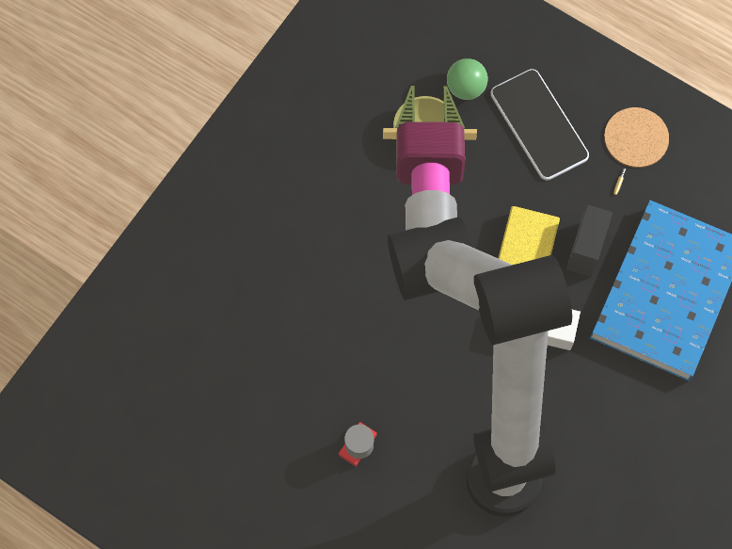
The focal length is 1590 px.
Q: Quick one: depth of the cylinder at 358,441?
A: About 6.6 ft.
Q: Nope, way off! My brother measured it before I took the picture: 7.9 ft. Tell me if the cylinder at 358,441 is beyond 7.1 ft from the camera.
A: yes
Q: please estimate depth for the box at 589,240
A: Depth: 8.2 ft.
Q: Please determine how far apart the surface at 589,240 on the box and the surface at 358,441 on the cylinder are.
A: It comes to 1.6 ft.
